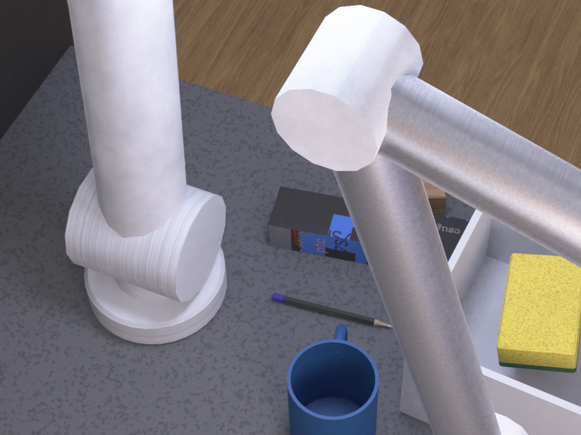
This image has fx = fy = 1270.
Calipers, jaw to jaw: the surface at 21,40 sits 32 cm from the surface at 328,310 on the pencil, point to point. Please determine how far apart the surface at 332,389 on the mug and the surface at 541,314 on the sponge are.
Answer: about 14.5 cm
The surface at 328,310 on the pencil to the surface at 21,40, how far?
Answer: 32 cm
